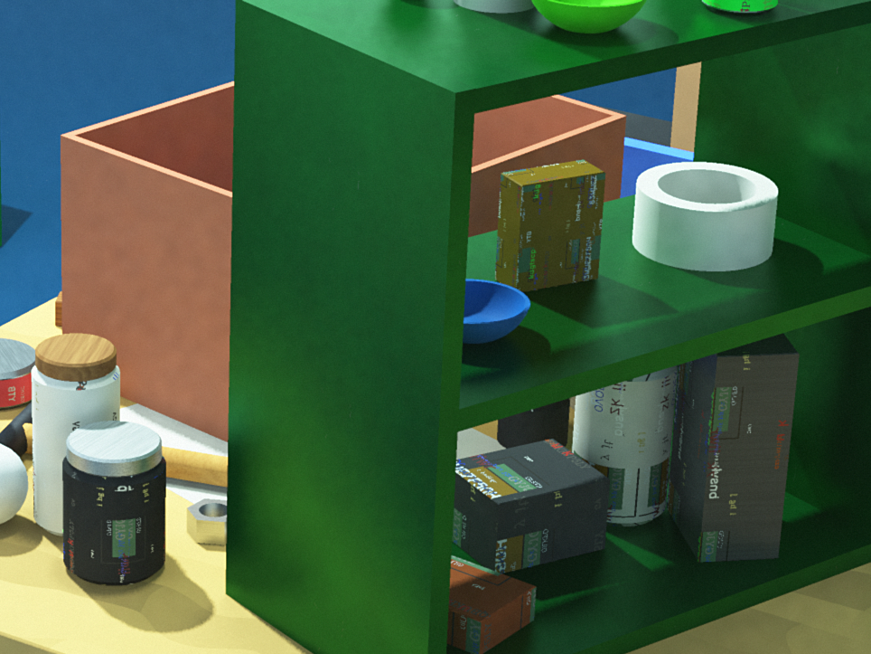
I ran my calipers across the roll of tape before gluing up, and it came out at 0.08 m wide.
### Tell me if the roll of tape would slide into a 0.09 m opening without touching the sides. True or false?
true

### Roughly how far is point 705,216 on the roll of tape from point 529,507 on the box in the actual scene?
0.19 m

